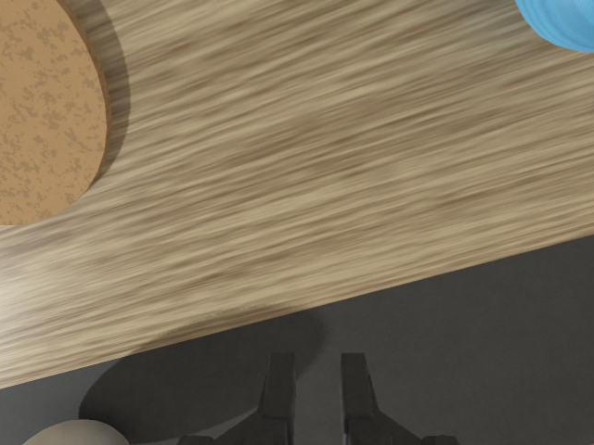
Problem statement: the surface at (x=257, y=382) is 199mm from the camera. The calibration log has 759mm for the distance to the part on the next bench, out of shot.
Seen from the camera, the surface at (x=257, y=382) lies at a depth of 199mm.
